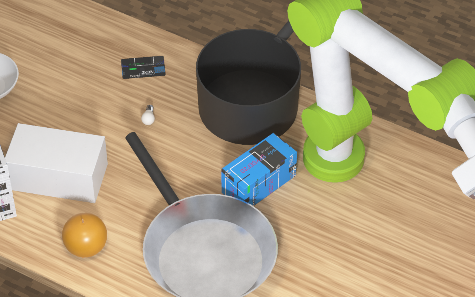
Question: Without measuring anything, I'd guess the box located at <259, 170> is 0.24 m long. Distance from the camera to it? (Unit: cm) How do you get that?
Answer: Physical size ≈ 14.9 cm
Opposite edges: (226, 195), (292, 148)
Size in pixels = √((292 - 226)² + (195 - 148)²) = 81 px
Focal length ≈ 1500 px
Depth = focal length × physical size / size in pixels = 1500 × 14.9 / 81 = 275.9 cm
